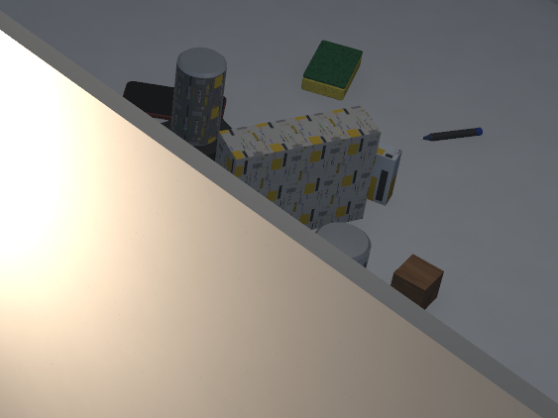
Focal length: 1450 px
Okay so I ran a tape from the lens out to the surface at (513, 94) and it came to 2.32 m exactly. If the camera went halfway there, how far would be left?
1.16 m
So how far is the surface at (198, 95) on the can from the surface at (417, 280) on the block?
0.38 m
